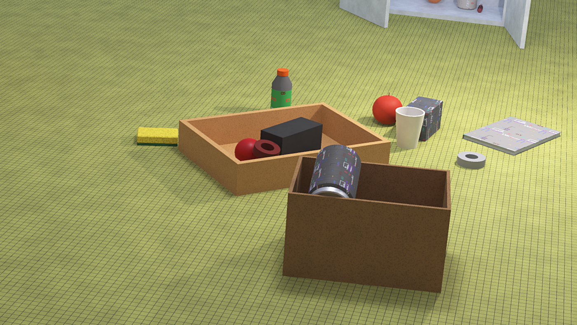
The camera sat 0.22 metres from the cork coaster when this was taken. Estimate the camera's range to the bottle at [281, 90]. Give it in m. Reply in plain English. About 3.11 metres.
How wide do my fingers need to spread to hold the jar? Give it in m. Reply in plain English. Around 0.09 metres across.
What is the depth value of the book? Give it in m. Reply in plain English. I'd say 3.08 metres.
